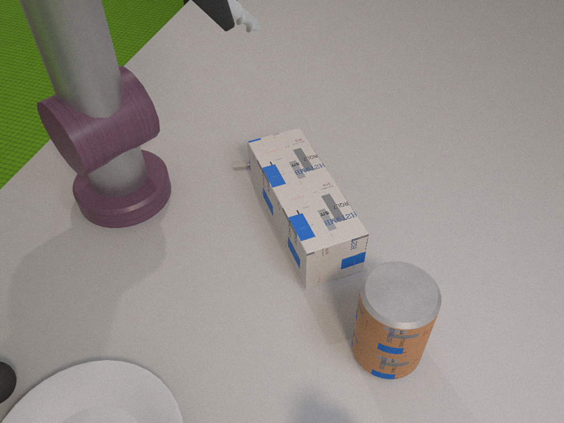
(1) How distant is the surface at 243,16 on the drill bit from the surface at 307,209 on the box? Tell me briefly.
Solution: About 0.318 meters, straight-line.
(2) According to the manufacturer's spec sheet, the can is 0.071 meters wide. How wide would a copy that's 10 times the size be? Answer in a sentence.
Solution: That would be 0.71 meters.
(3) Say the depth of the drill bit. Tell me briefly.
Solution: 0.309 meters.
